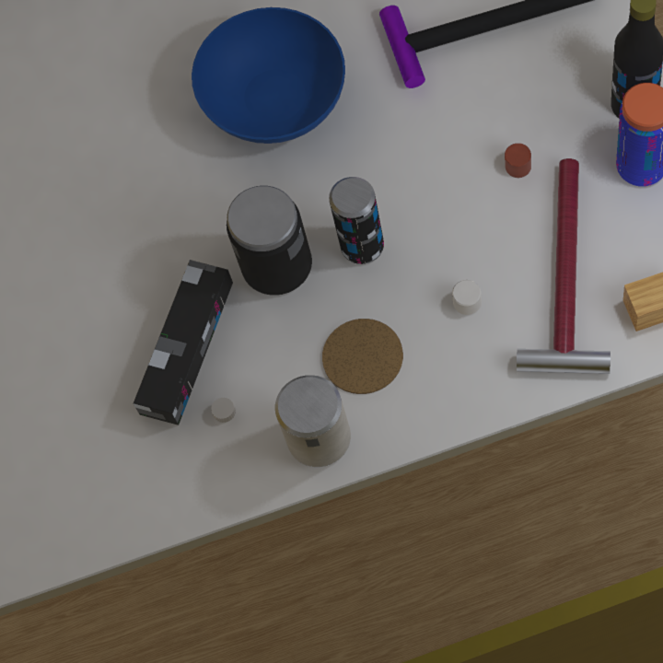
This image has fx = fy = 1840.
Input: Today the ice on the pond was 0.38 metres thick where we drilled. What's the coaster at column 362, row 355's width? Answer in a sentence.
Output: The span of the coaster at column 362, row 355 from edge to edge is 0.09 metres.
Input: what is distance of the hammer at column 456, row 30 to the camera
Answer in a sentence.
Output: The depth at the hammer at column 456, row 30 is 2.33 metres.
